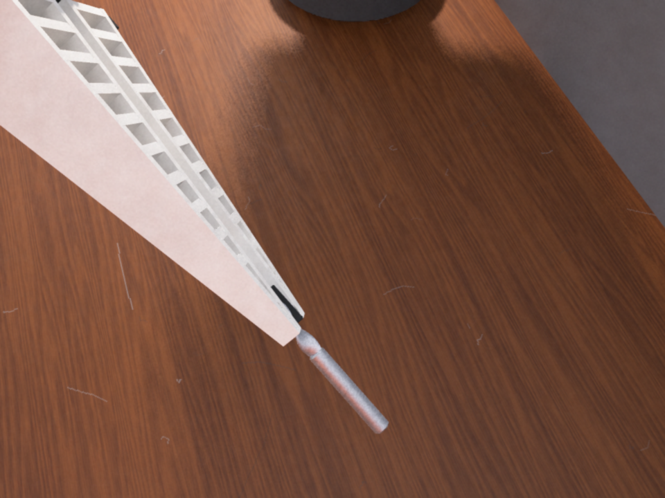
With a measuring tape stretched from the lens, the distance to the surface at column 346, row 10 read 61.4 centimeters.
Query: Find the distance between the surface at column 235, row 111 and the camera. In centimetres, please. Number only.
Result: 57.1
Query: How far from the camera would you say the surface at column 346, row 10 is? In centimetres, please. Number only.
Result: 61.4
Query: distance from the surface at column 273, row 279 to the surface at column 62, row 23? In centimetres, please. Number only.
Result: 10.2
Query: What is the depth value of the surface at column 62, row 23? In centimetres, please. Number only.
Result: 20.6
